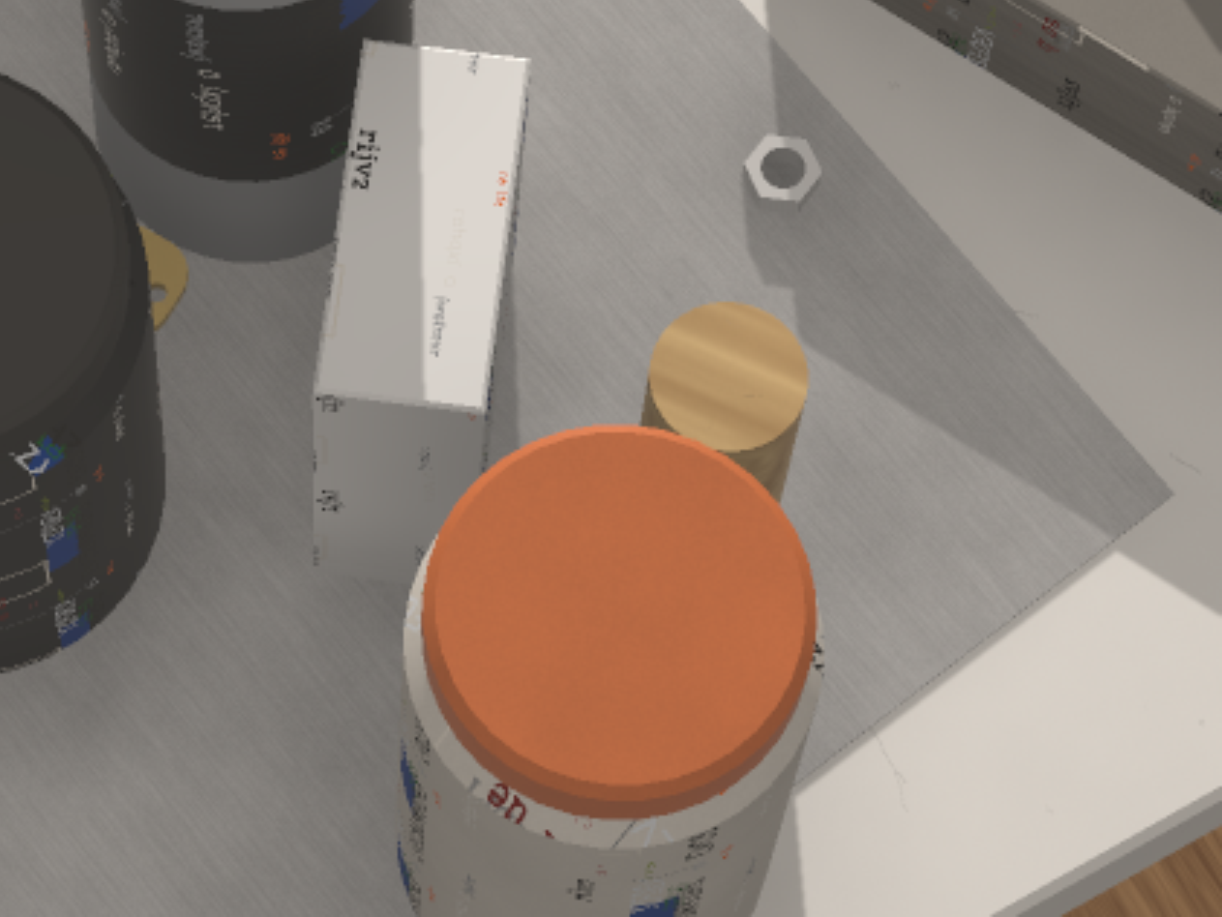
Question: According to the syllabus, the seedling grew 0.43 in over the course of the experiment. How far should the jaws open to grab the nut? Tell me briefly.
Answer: 0.6 in wide.

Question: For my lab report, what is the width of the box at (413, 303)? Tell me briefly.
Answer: About 1.2 in across.

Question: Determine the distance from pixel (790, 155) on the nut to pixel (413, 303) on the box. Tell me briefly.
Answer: Roughly 5.3 in.

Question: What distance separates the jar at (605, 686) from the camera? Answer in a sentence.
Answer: The jar at (605, 686) sits about 32.2 in away.

